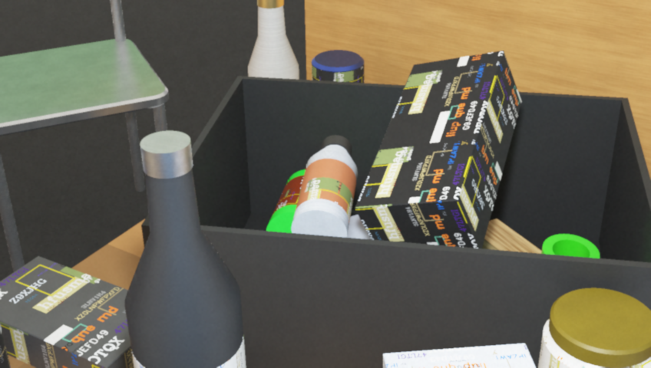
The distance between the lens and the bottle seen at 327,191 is 80cm.
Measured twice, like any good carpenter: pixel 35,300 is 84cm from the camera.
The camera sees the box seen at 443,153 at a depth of 75cm.
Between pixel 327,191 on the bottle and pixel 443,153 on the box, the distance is 11cm.
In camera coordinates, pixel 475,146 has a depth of 75cm.
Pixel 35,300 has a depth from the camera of 84cm.
